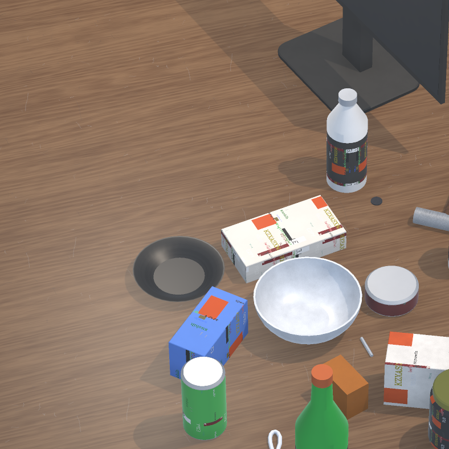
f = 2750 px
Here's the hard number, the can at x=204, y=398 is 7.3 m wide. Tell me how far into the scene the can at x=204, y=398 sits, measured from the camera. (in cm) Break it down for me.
7.3 m can't be right, so I'll go by the picture.
True size ≈ 6.5 cm
Endpoints: (182, 399), (225, 397)
Size in pixels = √((225 − 182)² + (399 − 397)²) = 43 px
Depth = focal length × true size ÷ size in pixels = 2750 × 6.5 ÷ 43 = 415.7 cm
